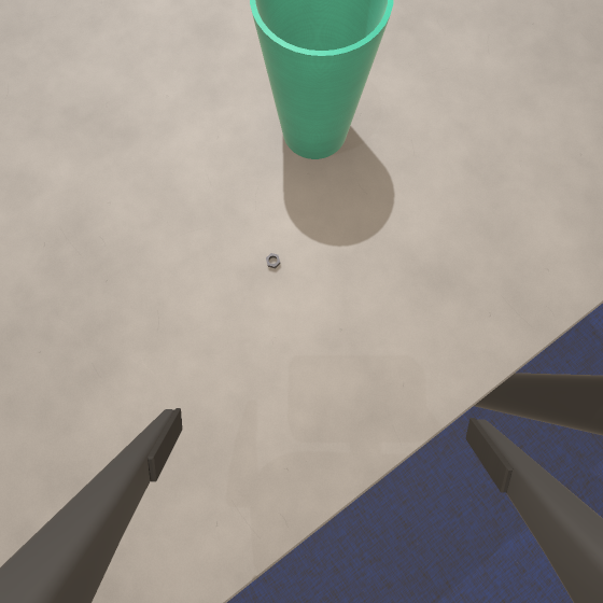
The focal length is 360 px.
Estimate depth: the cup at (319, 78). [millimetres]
192 millimeters.
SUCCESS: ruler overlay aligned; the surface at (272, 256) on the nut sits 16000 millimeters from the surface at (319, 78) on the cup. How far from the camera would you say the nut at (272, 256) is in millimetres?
267 millimeters.
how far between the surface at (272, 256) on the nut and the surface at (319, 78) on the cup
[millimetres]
I think there's been a mix-up: it looks like 119 millimeters, not 16000 millimeters.
